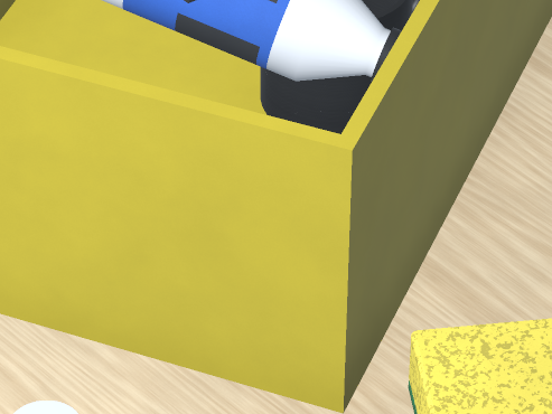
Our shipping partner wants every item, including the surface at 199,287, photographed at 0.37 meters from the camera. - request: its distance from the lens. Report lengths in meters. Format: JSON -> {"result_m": 1.31}
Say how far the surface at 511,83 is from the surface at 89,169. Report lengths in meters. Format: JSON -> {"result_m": 0.31}
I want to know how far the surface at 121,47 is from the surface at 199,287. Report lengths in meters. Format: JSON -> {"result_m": 0.27}
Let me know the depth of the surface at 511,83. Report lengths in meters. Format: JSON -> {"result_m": 1.5}
